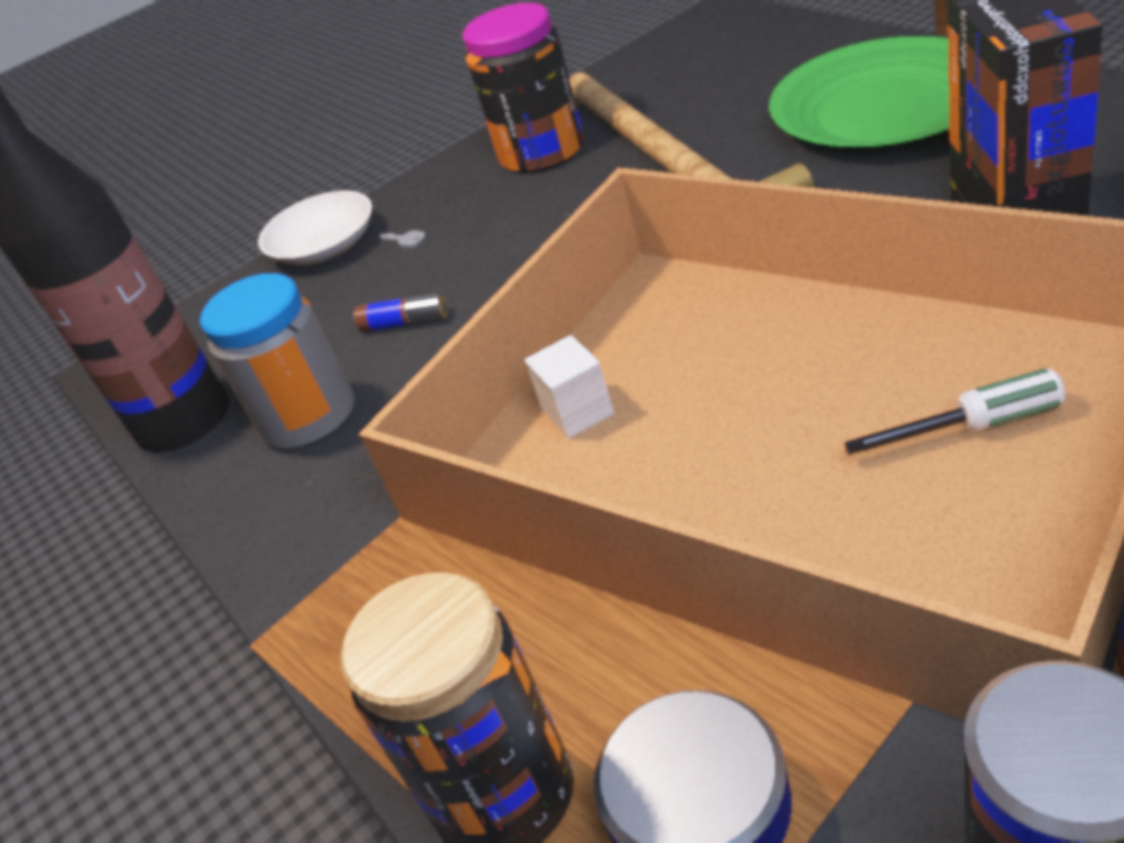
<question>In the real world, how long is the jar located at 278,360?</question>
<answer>Maybe 12.2cm.</answer>
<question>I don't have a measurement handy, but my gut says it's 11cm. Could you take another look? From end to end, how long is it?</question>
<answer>Roughly 12.2cm at its longest.</answer>
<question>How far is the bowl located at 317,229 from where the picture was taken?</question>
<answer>Somewhere near 100.1cm.</answer>
